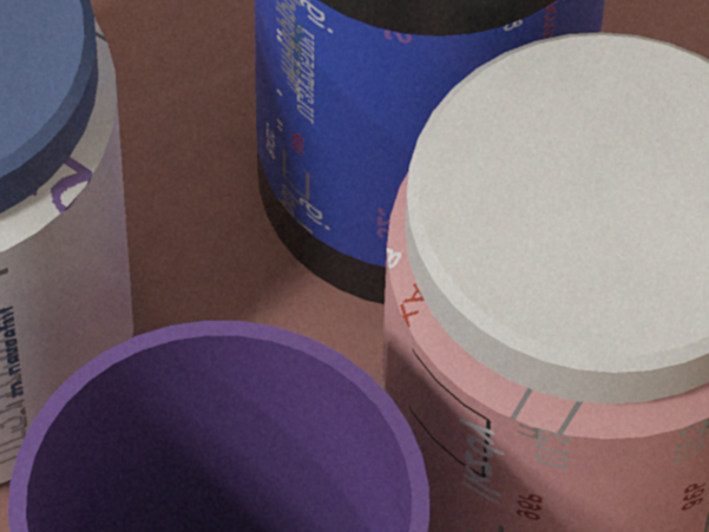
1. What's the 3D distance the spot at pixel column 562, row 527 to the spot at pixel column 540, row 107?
8 cm.
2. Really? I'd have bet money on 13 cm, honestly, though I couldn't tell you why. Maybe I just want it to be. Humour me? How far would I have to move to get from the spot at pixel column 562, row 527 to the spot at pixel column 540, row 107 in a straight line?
8 cm.
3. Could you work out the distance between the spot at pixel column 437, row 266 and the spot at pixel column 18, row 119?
8 cm.
